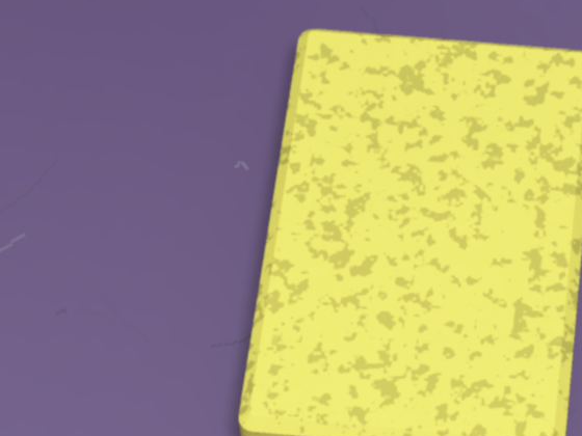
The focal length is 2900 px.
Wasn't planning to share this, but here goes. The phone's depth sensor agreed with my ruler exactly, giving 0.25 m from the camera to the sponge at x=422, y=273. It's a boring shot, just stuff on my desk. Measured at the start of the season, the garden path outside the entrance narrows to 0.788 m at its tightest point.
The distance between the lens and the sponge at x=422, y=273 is 0.25 m.
